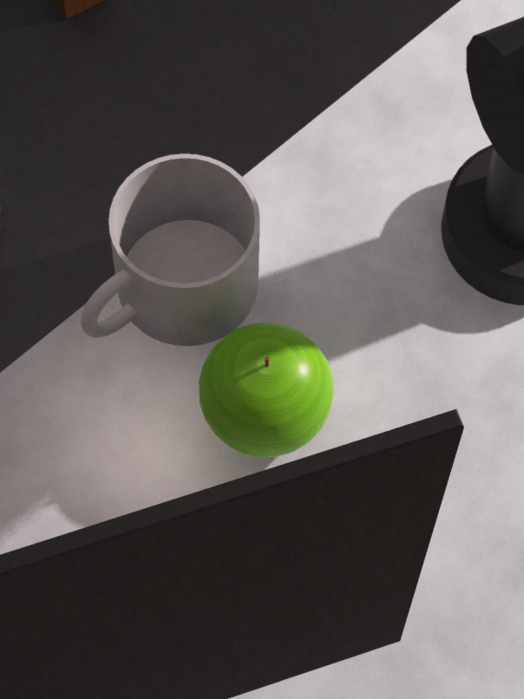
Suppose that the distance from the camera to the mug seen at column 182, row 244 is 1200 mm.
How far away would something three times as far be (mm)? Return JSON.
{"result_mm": 3600}

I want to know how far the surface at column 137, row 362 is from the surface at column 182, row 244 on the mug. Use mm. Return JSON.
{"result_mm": 84}

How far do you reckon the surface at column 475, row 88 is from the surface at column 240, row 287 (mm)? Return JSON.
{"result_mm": 186}

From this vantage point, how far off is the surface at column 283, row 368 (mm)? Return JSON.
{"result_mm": 1092}

